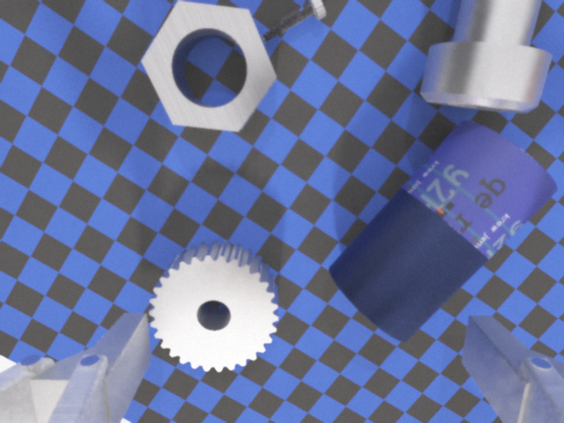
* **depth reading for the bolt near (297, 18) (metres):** 0.119
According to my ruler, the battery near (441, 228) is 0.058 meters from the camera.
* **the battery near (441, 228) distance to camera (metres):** 0.058
